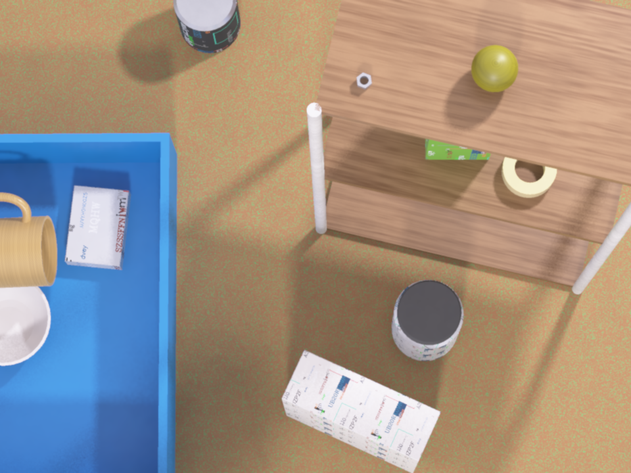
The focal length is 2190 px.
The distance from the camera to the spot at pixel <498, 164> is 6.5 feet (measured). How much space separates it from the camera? 6.5 feet, as you mentioned.
